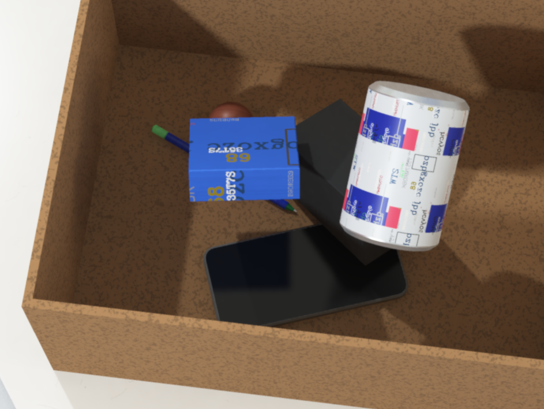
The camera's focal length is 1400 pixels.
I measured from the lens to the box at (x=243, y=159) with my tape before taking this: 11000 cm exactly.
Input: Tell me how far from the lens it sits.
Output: 11000 cm can't be right. It looks like about 103.9 cm.
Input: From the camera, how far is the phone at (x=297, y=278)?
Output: 113.6 cm.
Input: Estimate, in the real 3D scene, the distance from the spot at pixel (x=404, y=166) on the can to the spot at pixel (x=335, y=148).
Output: 12.8 cm.
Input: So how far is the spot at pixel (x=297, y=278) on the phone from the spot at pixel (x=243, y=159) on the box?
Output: 14.1 cm.
